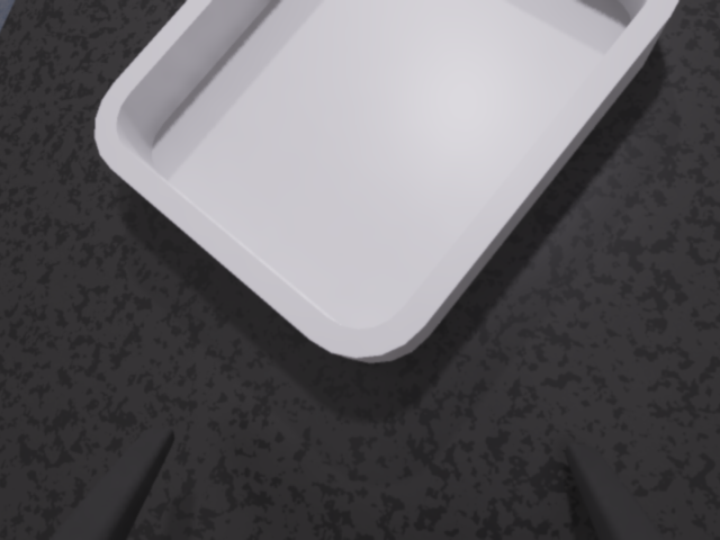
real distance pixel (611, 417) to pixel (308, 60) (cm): 15.5
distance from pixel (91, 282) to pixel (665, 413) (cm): 19
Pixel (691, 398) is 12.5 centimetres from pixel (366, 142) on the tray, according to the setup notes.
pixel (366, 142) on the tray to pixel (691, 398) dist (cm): 12.5
